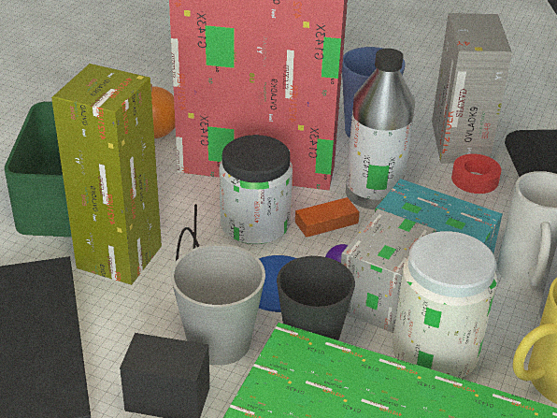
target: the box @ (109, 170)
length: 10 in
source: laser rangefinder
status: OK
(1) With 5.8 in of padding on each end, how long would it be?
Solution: 21.6 in
